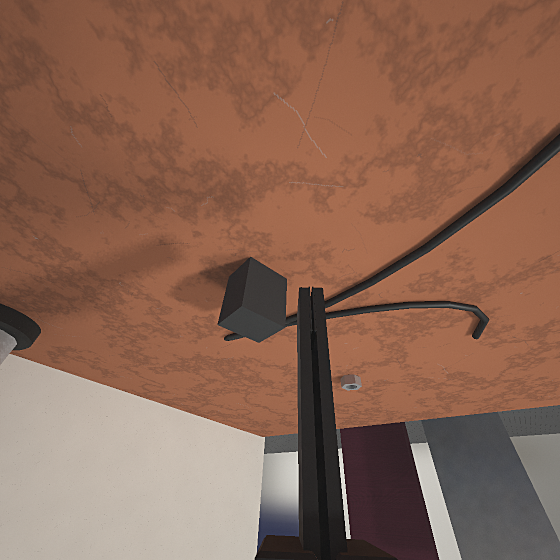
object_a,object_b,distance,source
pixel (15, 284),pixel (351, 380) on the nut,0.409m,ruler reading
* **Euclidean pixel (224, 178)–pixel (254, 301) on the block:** 0.086m
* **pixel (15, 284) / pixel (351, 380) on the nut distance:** 0.409m
